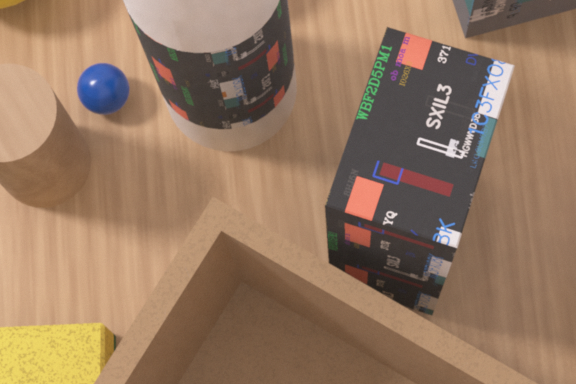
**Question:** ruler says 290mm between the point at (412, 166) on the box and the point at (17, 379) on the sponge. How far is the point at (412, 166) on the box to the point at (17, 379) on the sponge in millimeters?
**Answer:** 290mm

